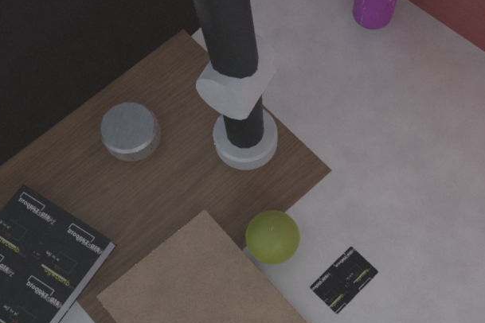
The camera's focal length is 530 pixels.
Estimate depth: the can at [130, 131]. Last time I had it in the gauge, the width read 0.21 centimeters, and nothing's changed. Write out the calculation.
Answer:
0.21 centimeters can't be right, so I'll go by the picture.
Real span ≈ 8.2 cm
Opposite edges: (104, 144), (156, 118)
Span in pixels = √((156 − 104)² + (144 − 118)²) = 58 px
Depth = focal length × real span / span in pixels = 530 × 8.2 / 58 = 74.9 cm
